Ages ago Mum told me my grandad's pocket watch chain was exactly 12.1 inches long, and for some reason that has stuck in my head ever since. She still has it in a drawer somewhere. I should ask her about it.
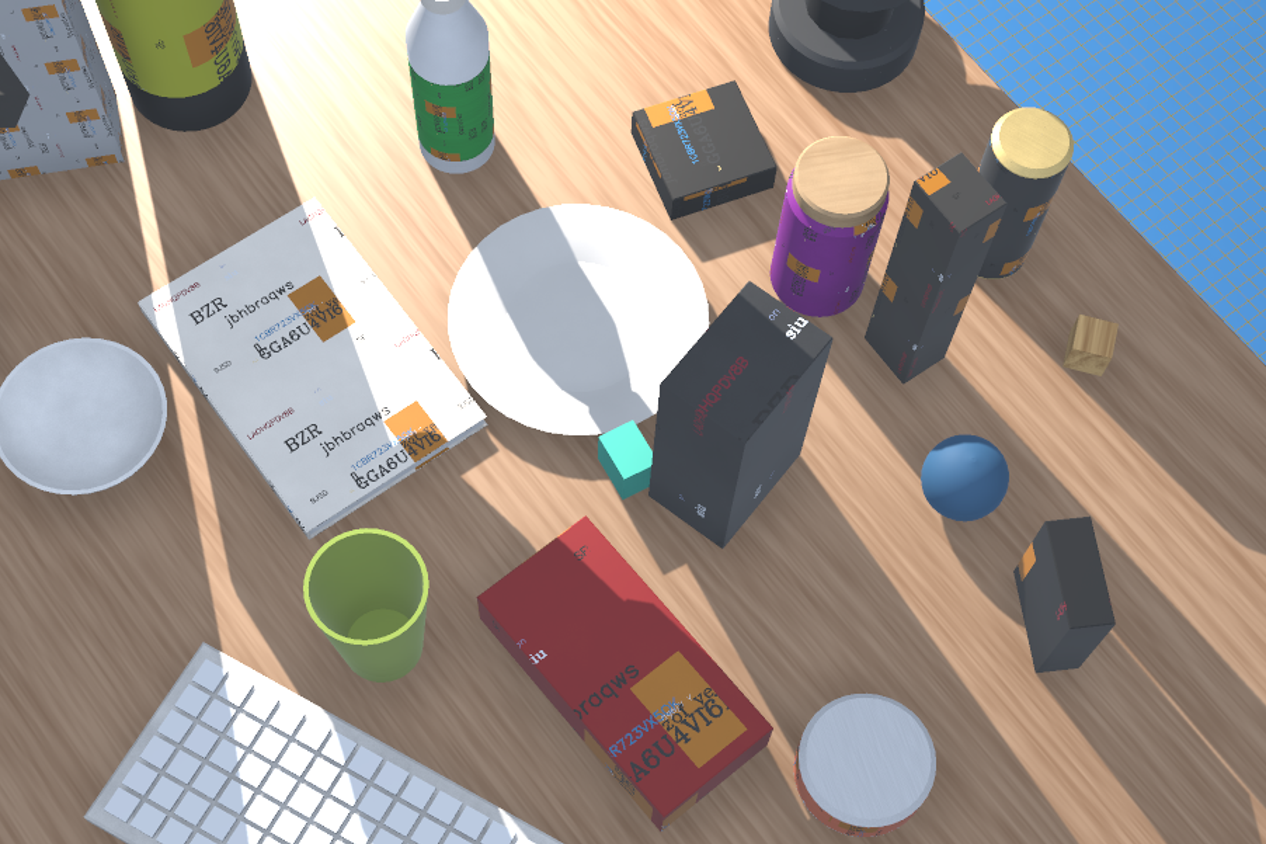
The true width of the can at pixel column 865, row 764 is 3.3 inches.
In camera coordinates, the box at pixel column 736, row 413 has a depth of 41.6 inches.
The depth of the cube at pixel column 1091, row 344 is 48.7 inches.
